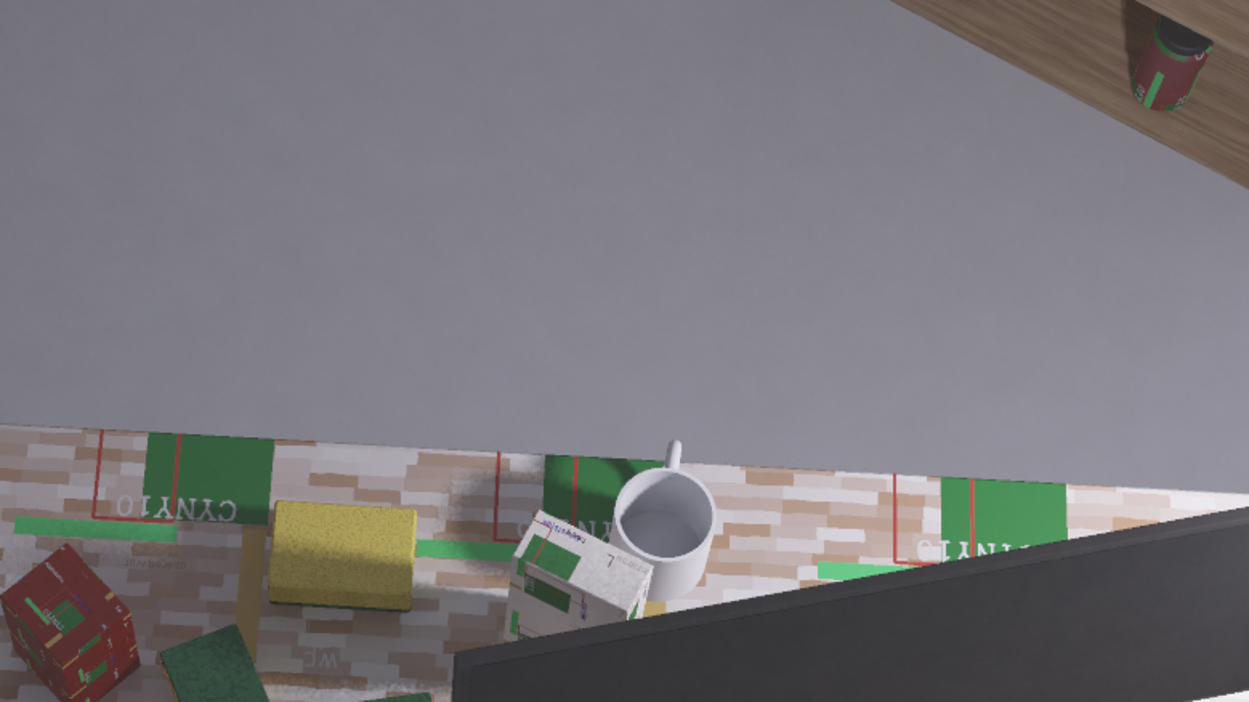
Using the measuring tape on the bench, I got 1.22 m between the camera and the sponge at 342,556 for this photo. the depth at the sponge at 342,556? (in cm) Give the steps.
Distance from the camera = 122.0 cm (your figure)
There's nothing to calculate: the depth is 122.0 cm.
